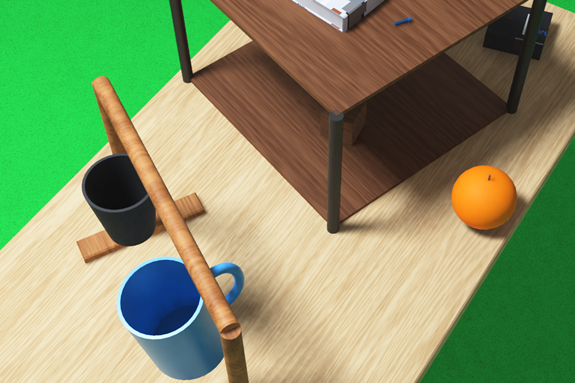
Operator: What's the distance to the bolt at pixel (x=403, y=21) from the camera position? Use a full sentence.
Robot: The bolt at pixel (x=403, y=21) sits 102.6 cm from the camera.
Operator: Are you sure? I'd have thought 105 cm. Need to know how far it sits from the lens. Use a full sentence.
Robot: The z-distance from the camera to the bolt at pixel (x=403, y=21) is 102.6 cm.
